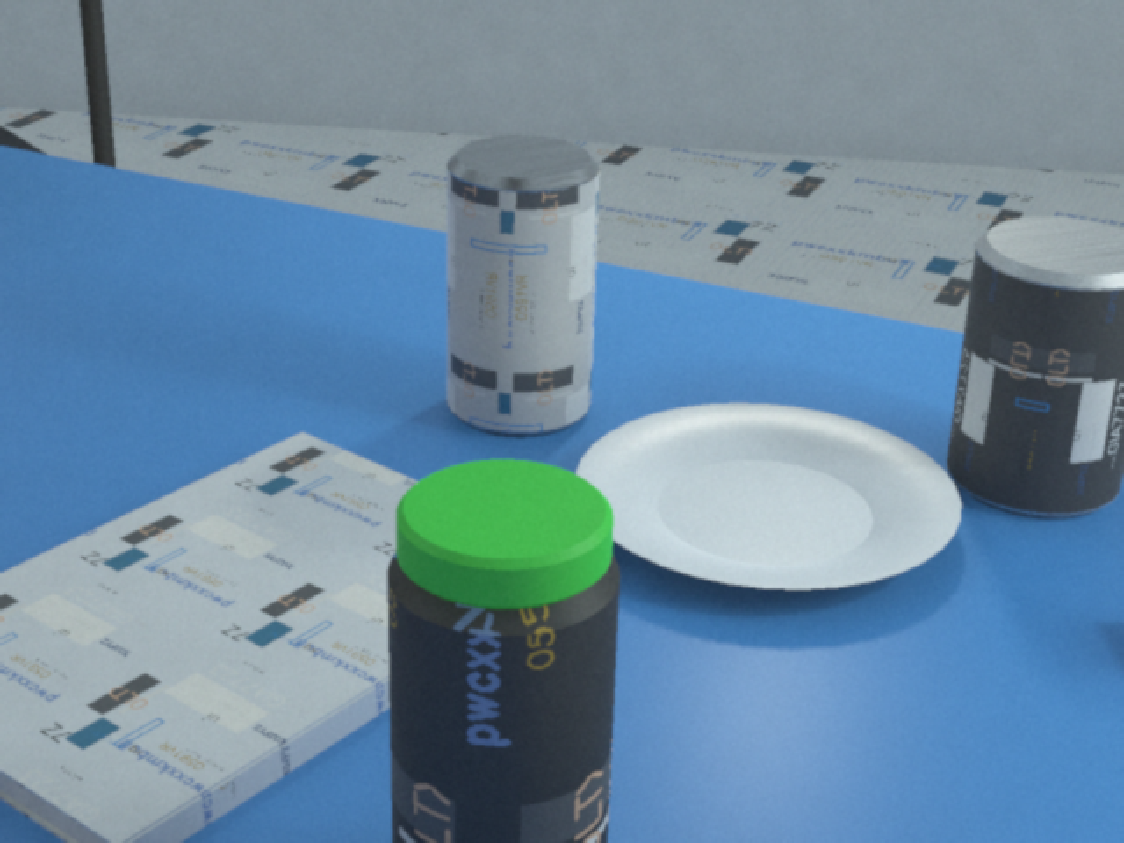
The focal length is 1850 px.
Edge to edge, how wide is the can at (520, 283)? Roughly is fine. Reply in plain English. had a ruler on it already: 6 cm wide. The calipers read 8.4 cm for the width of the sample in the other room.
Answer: Based on your figure, 6 cm.
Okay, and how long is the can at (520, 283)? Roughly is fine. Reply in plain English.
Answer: 12 cm end to end.
